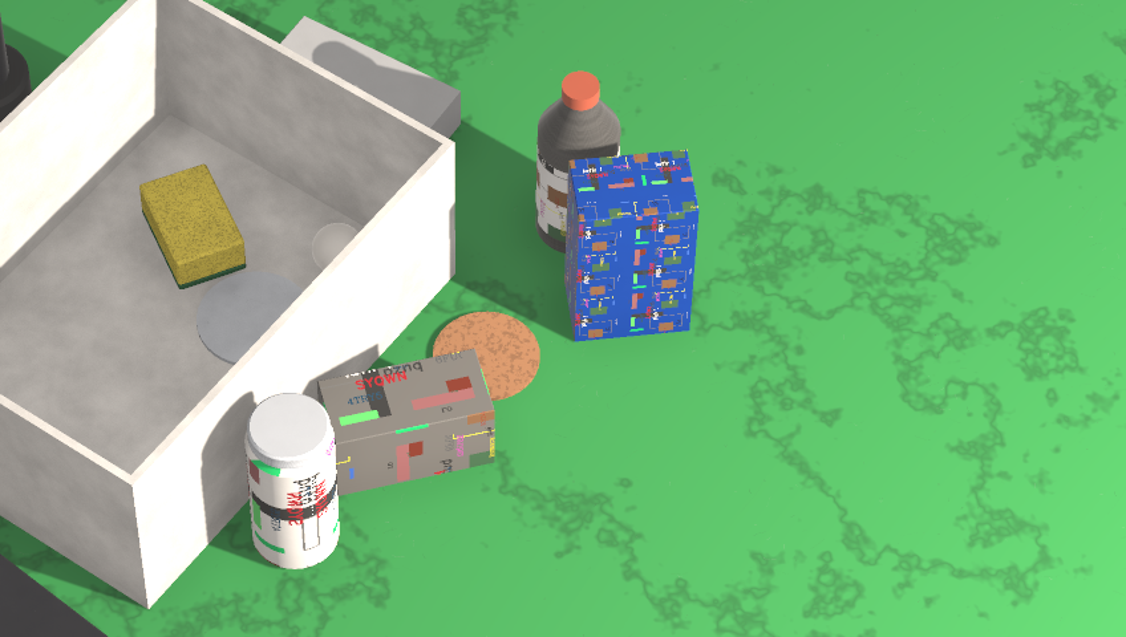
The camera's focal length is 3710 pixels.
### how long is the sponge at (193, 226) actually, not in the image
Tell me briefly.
About 0.1 m, I think.

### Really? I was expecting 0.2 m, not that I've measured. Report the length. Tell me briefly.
My estimate is 0.1 m.

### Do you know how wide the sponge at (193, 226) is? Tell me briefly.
I'd say 0.06 m.

